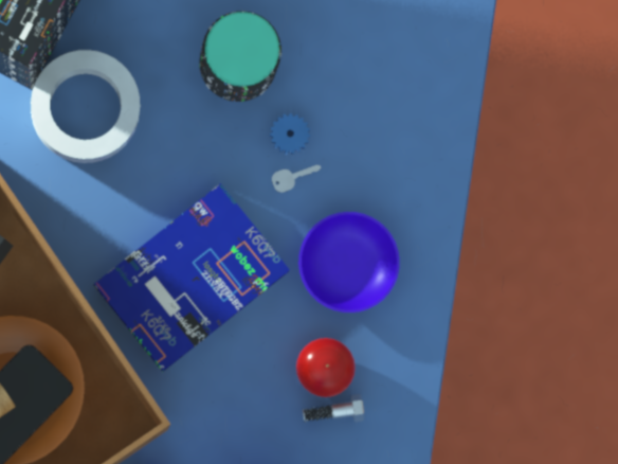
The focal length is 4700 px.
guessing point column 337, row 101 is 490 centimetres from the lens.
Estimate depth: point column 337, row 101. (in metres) 5.02 metres
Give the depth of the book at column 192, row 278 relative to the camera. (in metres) 4.96 metres
